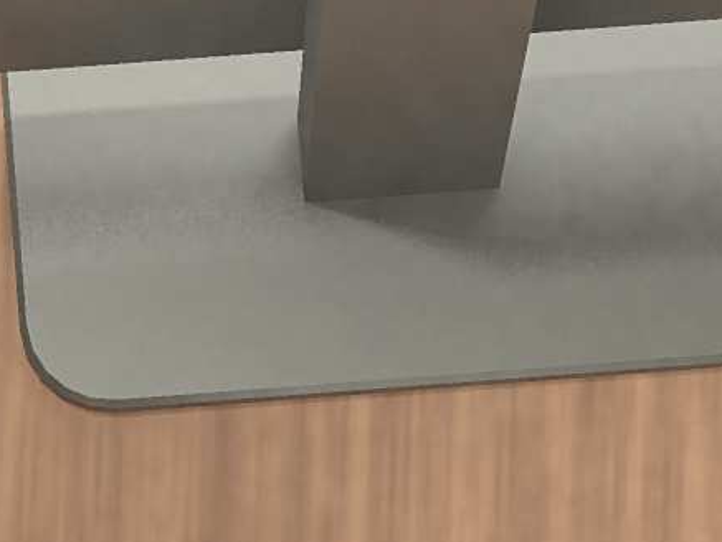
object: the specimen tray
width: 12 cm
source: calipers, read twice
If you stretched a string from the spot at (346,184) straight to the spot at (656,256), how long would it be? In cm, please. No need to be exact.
Approx. 9 cm.
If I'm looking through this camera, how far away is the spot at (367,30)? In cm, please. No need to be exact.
Approx. 184 cm.
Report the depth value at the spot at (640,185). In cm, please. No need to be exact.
Approx. 201 cm.
